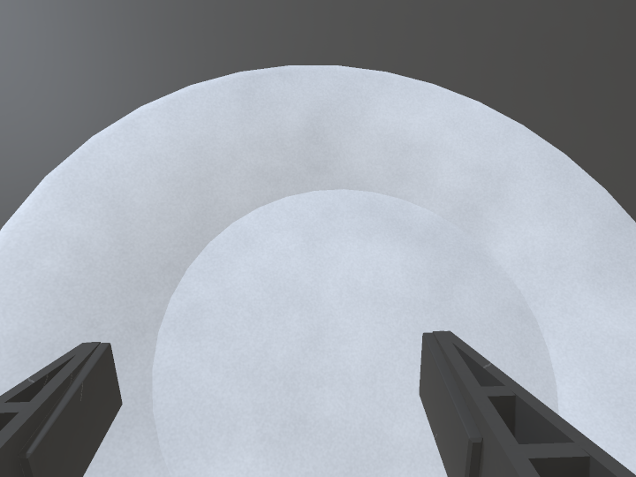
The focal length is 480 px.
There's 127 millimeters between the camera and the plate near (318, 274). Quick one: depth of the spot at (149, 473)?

98 millimeters

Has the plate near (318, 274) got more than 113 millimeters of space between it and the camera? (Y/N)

Y

